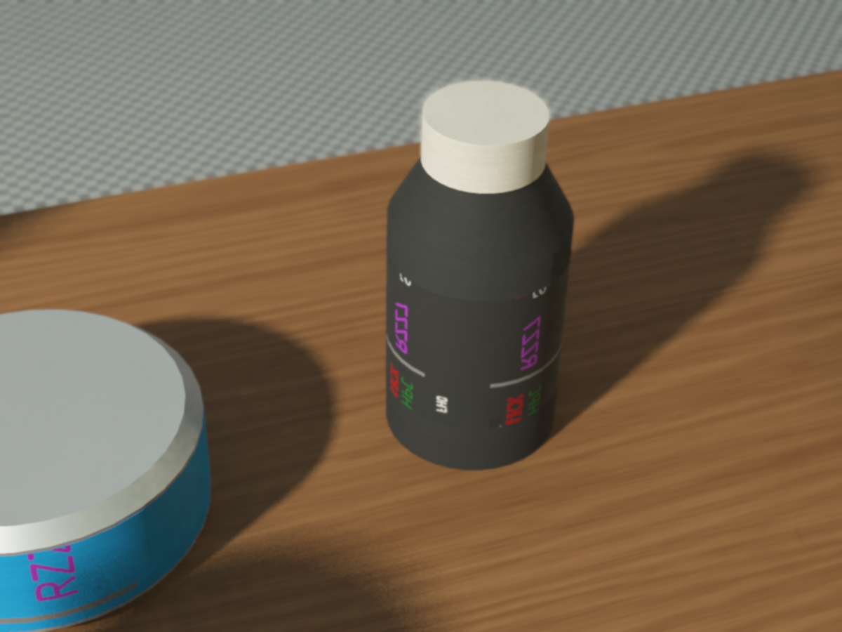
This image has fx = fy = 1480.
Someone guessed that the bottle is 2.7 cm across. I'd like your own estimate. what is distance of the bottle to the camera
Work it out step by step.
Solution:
Actual size ≈ 4.5 cm
Edges: (386, 273), (568, 276)
Apparent size = √((568 - 386)² + (276 - 273)²) = 182 px
Depth = focal length × actual size / apparent size = 1480 × 4.5 / 182 = 36.6 cm
